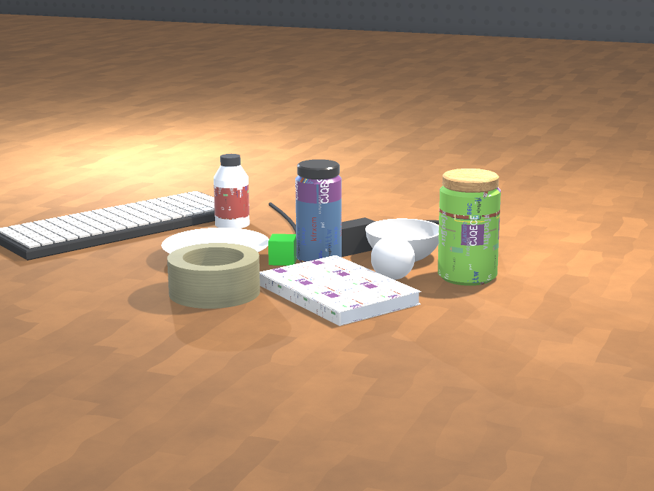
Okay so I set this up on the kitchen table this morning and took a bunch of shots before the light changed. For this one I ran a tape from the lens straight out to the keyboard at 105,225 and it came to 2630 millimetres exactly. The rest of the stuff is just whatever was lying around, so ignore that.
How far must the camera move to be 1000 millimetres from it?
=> 1630 millimetres
